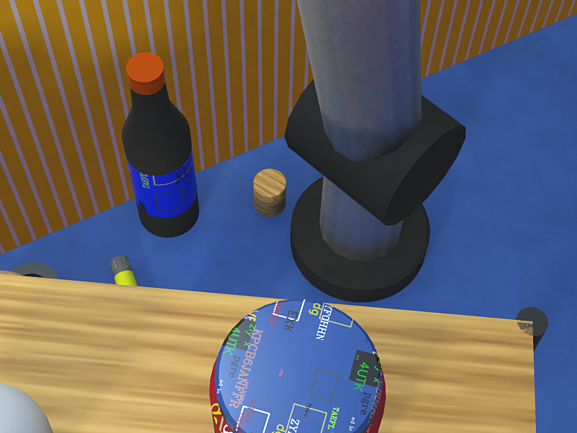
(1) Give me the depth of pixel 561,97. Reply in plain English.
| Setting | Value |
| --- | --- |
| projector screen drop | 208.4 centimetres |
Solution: Close to 109.9 centimetres.
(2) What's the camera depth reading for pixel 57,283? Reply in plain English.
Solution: That's 63.2 centimetres.
